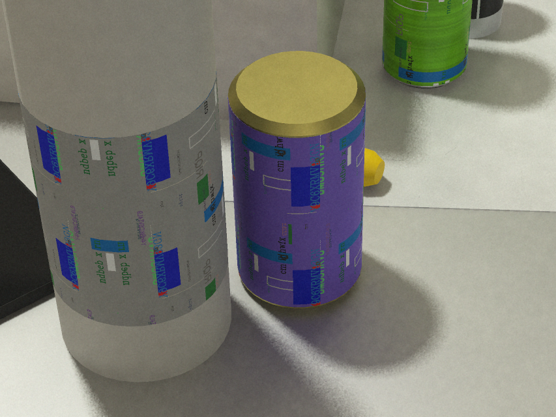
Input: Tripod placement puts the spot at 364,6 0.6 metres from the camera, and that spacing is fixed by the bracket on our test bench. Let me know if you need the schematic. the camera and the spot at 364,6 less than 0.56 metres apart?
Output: no
